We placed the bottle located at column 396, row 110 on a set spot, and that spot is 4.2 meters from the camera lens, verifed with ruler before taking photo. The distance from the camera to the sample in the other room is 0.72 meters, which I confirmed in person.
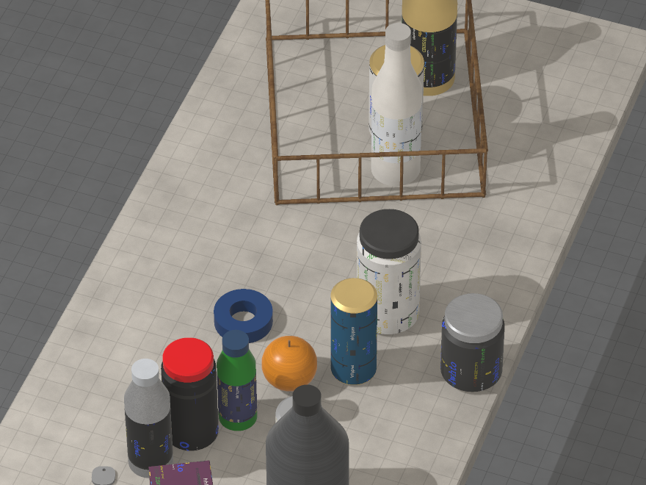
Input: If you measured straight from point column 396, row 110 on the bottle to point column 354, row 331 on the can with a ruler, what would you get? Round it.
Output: 0.3 meters.
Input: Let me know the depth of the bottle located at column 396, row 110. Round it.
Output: 4.2 meters.
